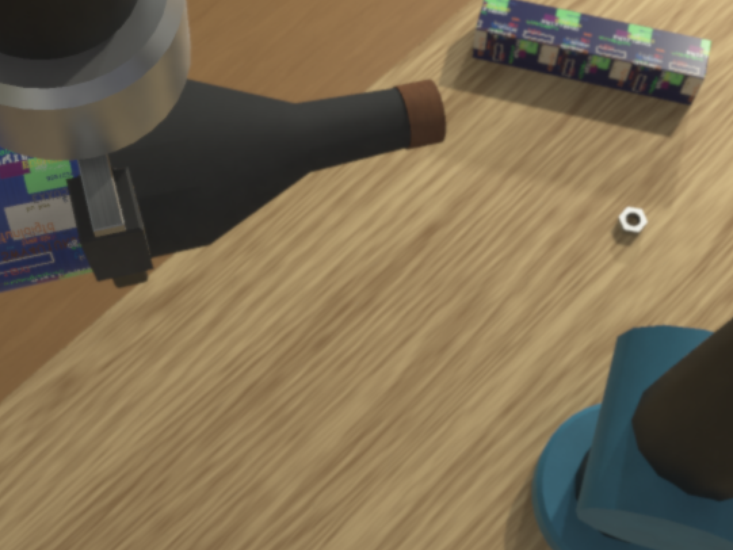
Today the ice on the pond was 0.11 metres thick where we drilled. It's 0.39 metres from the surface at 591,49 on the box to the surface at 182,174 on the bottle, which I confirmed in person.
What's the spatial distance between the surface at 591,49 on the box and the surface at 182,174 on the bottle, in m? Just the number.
0.39

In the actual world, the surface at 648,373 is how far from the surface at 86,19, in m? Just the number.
0.28

